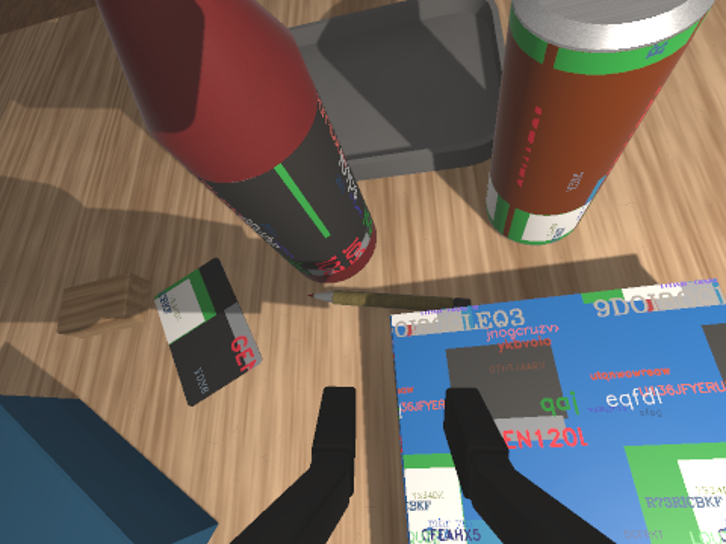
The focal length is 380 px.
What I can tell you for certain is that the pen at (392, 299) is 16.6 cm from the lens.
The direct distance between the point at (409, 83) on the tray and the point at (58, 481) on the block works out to 23.7 cm.
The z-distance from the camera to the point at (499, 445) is 6.4 cm.
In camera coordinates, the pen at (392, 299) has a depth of 16.6 cm.
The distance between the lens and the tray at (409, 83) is 21.3 cm.
